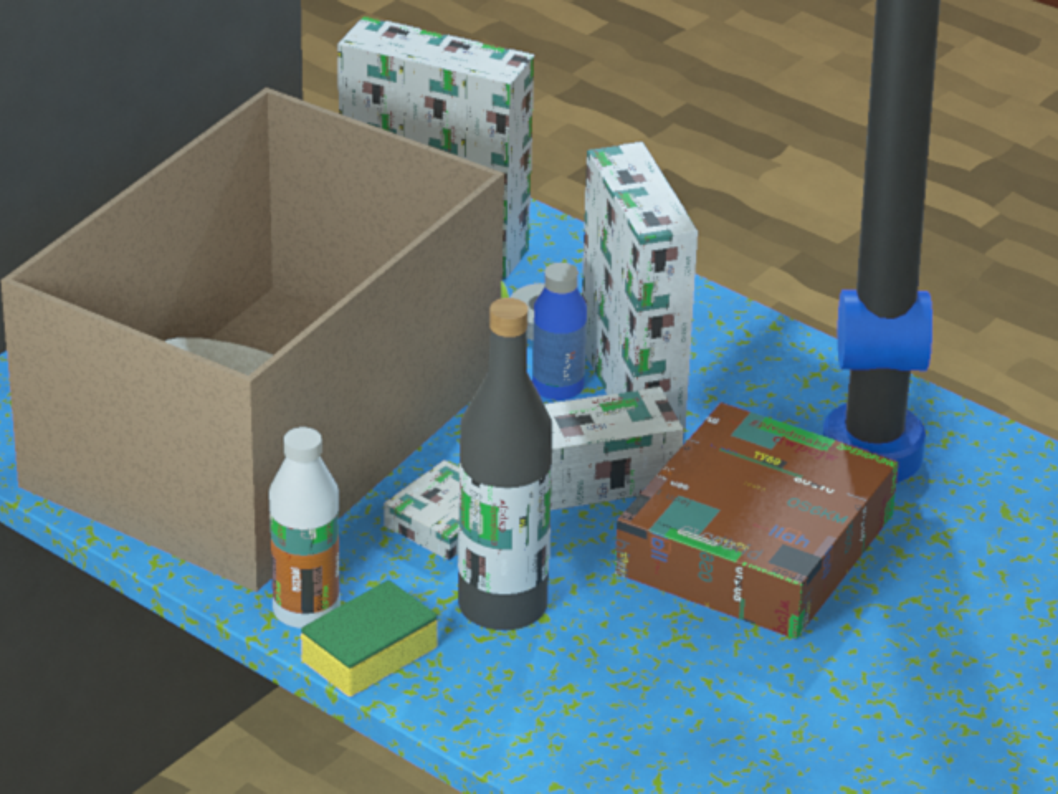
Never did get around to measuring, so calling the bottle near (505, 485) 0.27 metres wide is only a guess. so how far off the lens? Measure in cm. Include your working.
True span ≈ 7.4 cm
Edge pixels: (459, 463), (550, 464)
Apparent span = sqrt((550 - 459)^2 + (464 - 463)^2) = 91 px
Focal length ≈ 3440 px
Depth = focal length * true span / apparent span = 3440 * 7.4 / 91 = 279.7 cm
